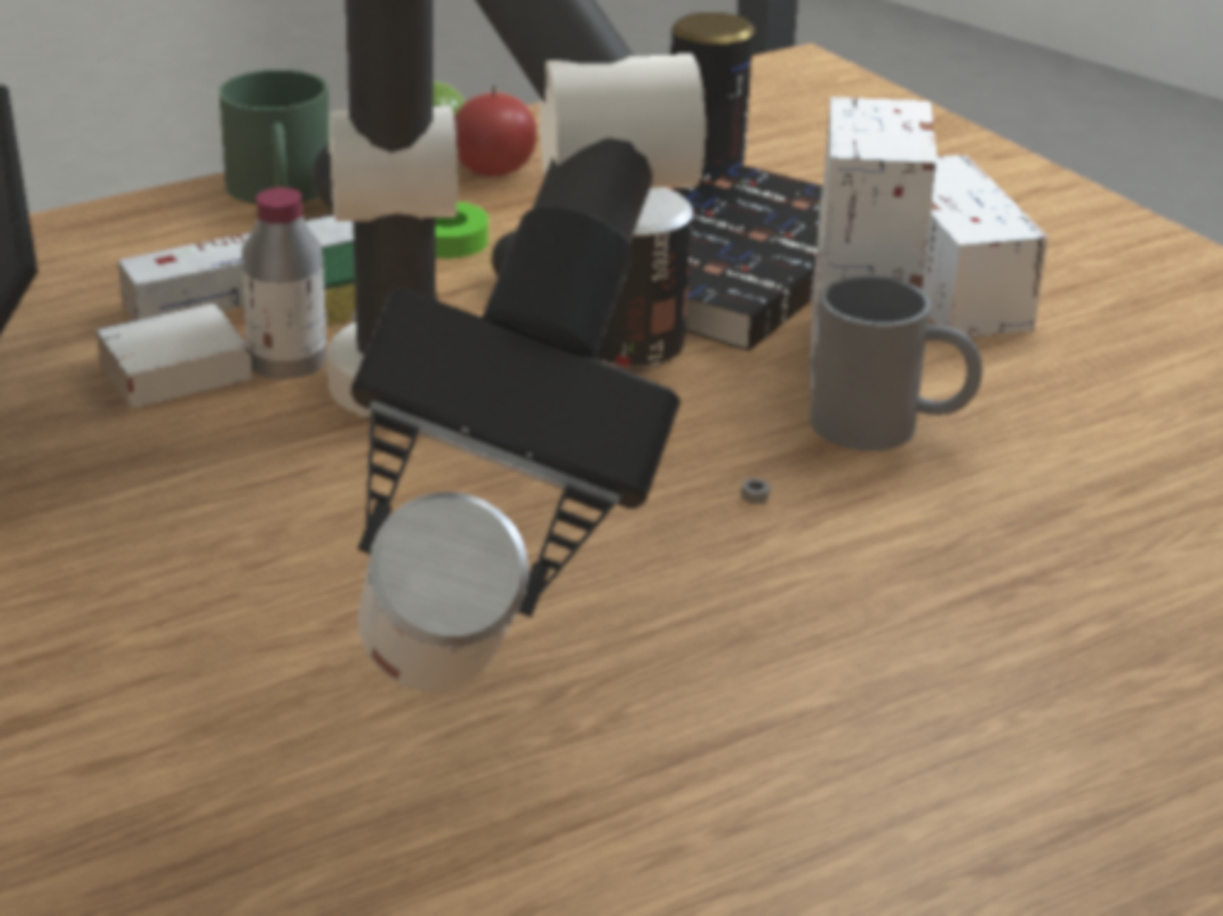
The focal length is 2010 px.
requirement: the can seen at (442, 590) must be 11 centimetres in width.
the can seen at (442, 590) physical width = 7 centimetres.
